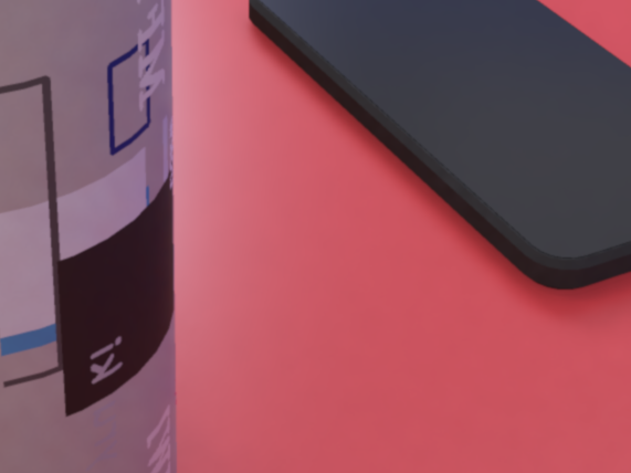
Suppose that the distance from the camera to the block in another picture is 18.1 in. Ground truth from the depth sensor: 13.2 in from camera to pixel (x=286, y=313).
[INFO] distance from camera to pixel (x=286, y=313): 13.2 in
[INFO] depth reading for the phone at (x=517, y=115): 15 in
